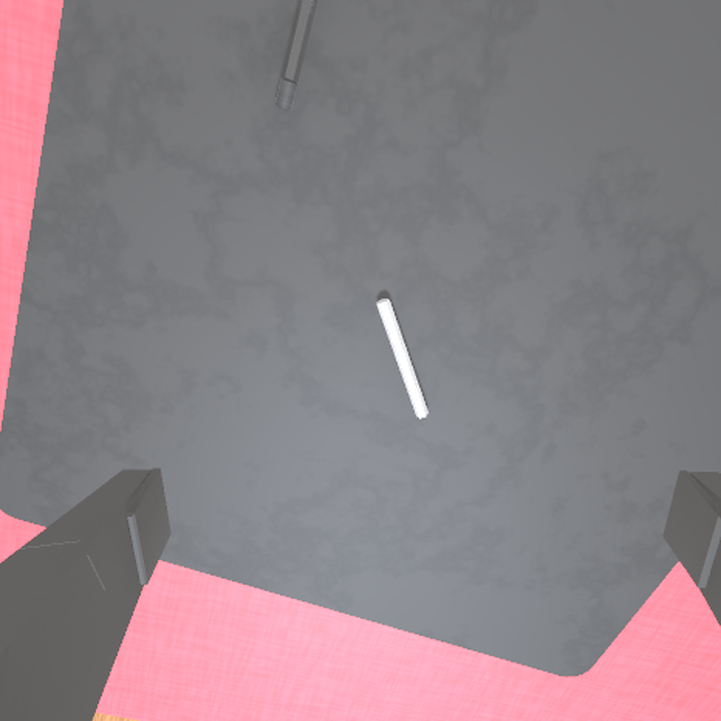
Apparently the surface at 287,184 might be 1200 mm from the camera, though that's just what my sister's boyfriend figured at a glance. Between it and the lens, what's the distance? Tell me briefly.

It's about 300 mm away.

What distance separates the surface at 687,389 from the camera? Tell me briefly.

342 mm from the camera.

